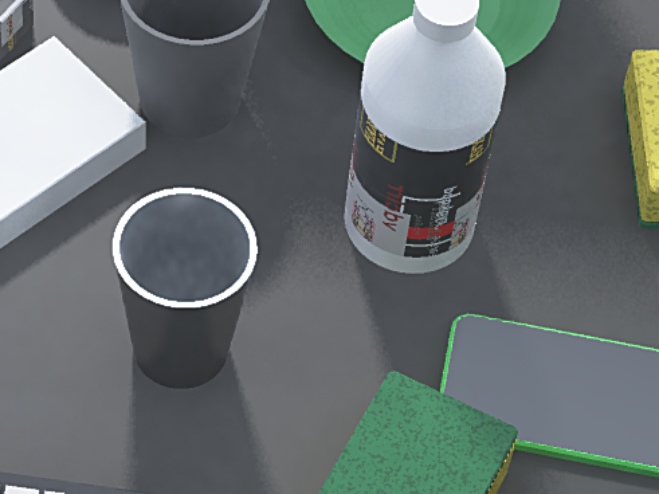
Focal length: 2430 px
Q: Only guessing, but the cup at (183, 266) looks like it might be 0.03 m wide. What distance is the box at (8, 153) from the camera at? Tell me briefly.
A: Roughly 1.27 m from the viewpoint.
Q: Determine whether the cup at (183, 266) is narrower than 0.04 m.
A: No.
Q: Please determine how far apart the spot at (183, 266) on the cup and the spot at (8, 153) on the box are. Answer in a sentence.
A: My estimate is 0.12 m.
